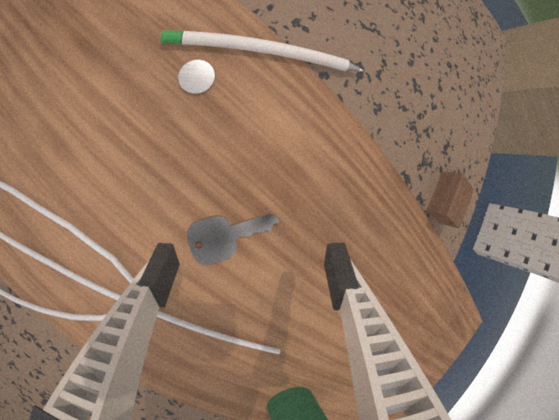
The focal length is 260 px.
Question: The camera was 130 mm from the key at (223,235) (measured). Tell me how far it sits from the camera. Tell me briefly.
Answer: Depth: 130 mm.

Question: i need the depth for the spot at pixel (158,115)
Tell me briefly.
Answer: That's 113 mm.

